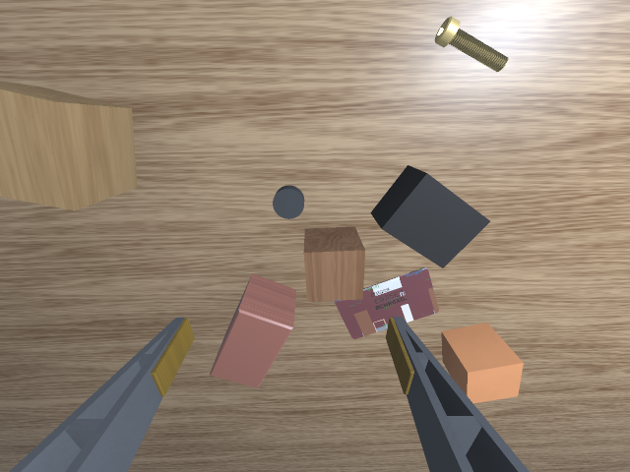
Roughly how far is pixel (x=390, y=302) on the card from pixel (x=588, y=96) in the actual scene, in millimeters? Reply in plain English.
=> Around 196 millimeters, point to point.
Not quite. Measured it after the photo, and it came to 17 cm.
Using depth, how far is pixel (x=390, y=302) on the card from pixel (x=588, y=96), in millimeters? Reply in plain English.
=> Using the given value, 170 millimeters.
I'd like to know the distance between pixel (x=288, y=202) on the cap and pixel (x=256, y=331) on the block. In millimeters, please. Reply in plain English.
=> Straight line: 82 millimeters.
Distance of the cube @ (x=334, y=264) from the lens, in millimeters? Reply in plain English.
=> It's 140 millimeters away.
